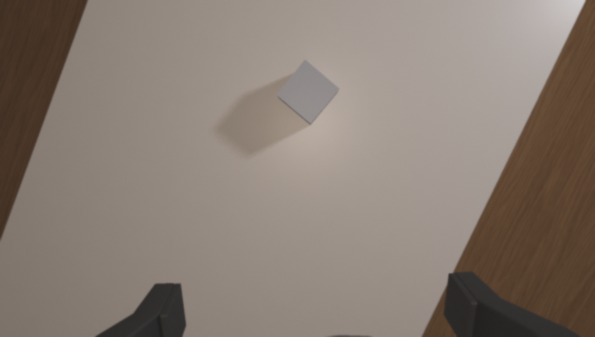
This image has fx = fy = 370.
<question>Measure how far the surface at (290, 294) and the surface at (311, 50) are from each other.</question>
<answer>0.297 m.</answer>
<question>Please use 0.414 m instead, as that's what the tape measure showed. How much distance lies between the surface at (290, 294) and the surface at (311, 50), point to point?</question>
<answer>0.414 m.</answer>
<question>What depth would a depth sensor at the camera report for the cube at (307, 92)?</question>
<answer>0.55 m.</answer>
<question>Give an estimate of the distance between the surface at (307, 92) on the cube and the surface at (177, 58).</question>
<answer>0.236 m.</answer>
